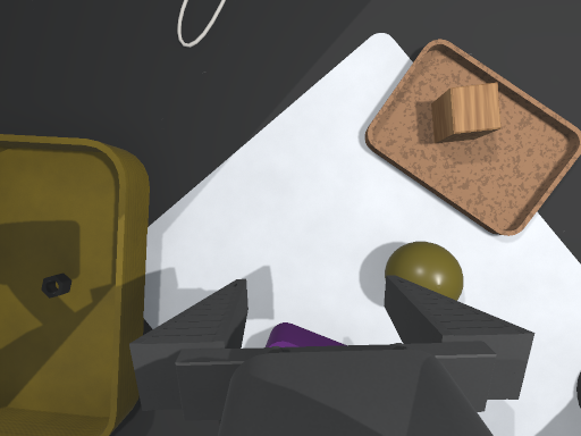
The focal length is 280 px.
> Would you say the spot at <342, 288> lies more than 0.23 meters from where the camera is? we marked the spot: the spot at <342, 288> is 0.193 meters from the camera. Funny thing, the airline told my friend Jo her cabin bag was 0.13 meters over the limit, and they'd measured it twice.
No
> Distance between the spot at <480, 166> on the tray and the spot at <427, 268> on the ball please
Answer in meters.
Roughly 0.085 meters
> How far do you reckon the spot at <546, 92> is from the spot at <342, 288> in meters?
Roughly 0.184 meters
